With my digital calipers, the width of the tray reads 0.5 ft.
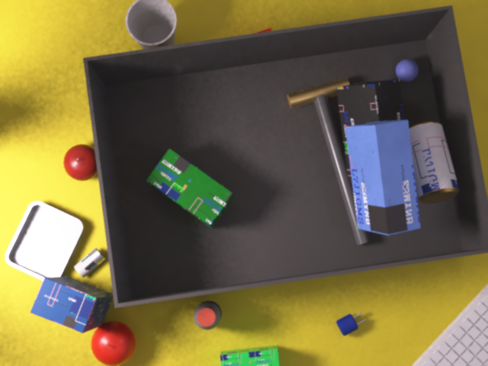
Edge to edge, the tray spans 0.5 ft.
